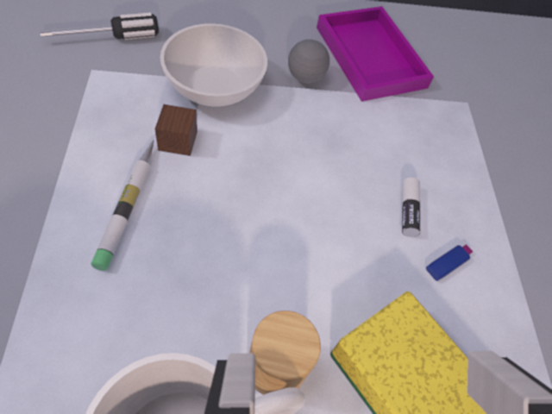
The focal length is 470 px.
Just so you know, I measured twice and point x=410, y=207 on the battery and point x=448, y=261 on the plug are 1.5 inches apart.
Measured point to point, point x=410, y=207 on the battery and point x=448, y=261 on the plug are 1.5 inches apart.
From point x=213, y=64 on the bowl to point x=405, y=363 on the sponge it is 9.3 inches.
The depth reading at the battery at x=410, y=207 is 11.2 inches.
